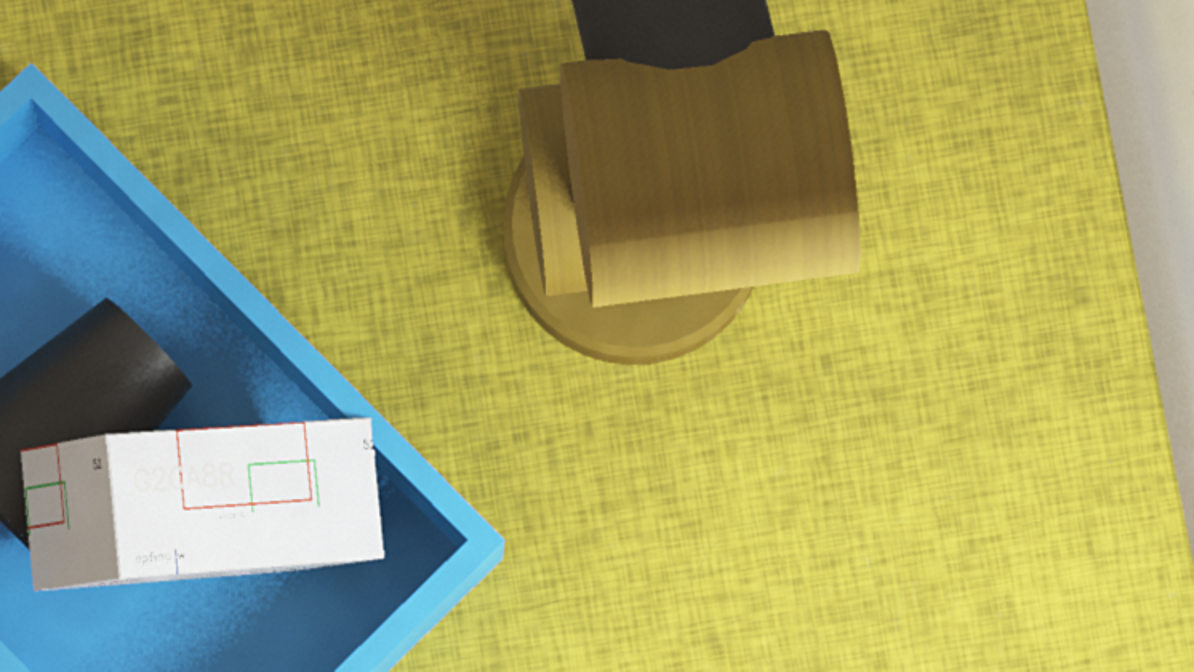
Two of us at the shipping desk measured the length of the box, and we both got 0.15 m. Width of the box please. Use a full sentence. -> The width of the box is 0.06 m.
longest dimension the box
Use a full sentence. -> Along its longest axis, the box measures 0.15 m.
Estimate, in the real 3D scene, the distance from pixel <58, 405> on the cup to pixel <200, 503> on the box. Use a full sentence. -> In the real scene, pixel <58, 405> on the cup and pixel <200, 503> on the box are separated by 0.09 m, point to point.
